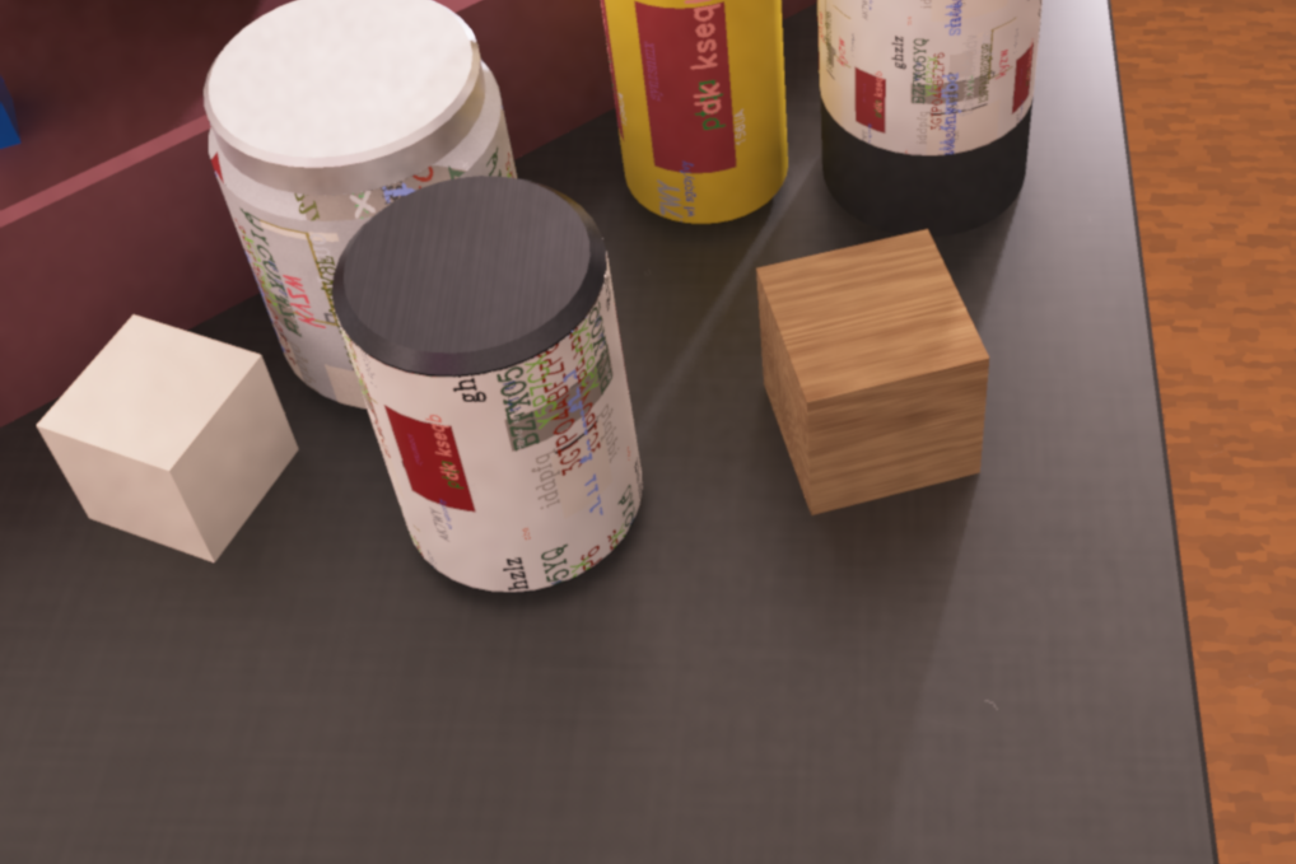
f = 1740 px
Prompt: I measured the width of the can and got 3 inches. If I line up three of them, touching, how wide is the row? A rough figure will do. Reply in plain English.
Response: Going by the figure you gave, it's 9 inches.

